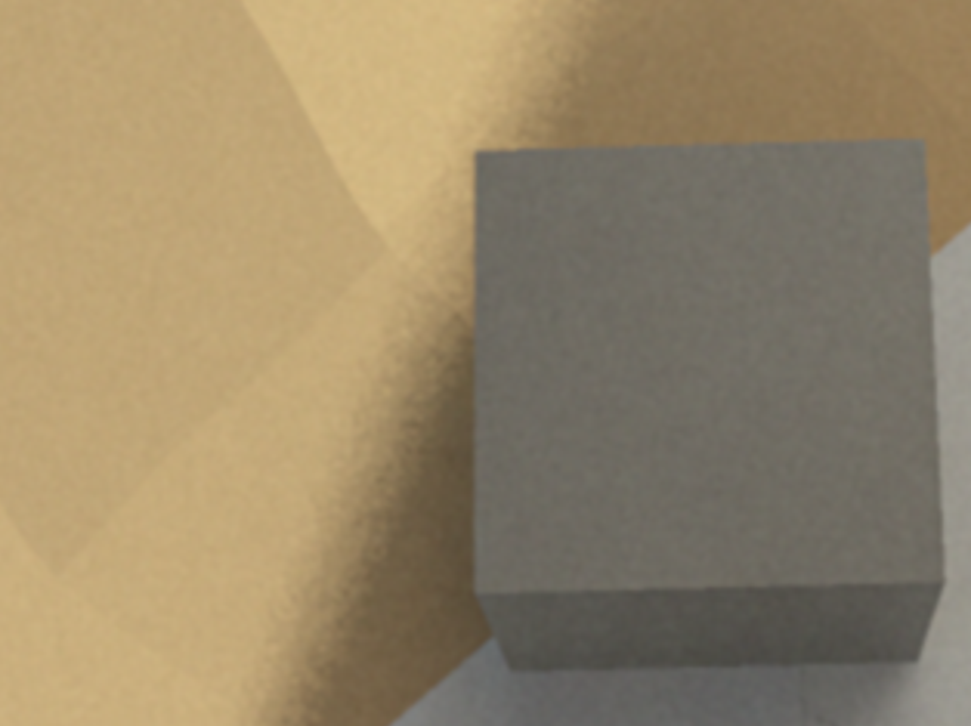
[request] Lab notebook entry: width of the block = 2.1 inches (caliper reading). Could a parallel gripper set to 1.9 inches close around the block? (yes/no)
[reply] No
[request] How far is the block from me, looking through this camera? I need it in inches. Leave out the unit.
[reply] 13.3
